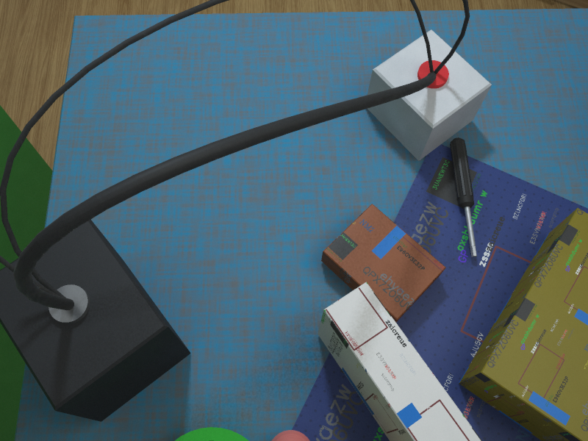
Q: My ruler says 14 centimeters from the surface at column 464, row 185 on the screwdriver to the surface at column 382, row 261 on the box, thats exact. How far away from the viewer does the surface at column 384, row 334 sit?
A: Approx. 52 centimeters
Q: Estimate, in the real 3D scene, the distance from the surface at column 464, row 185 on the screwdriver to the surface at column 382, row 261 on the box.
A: 14 centimeters
